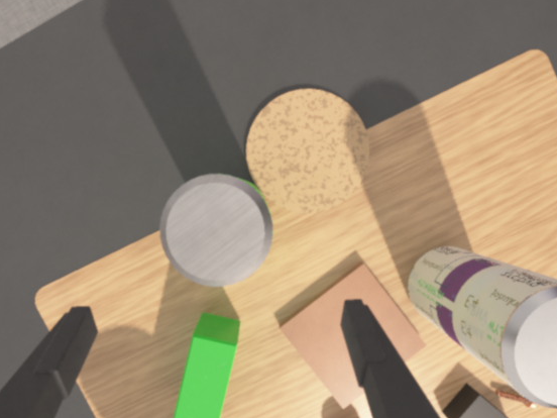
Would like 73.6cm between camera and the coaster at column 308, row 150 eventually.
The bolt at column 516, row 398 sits 30.9cm from the camera.
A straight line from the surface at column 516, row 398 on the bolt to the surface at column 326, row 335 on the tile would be 17.4cm long.
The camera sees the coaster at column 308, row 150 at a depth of 28.7cm.
